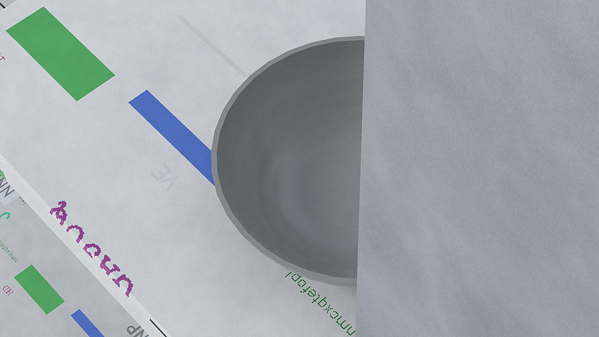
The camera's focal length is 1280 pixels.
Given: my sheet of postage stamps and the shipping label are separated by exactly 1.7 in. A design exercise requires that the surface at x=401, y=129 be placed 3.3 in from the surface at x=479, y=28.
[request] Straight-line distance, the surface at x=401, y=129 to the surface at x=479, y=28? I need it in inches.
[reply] roughly 3.7 in
